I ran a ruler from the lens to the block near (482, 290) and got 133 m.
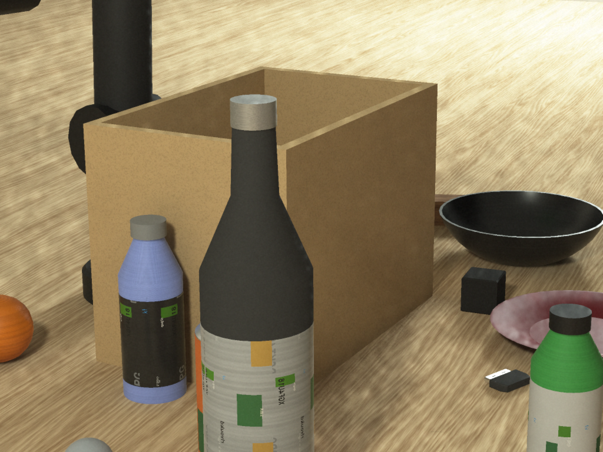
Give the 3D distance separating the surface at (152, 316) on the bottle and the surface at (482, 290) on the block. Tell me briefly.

I'd say 37cm.

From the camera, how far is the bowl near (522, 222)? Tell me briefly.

It's 157cm away.

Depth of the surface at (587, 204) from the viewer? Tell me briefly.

Close to 153cm.

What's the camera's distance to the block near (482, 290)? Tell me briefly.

I think there's been a mix-up: it looks like 133cm, not 133 m.

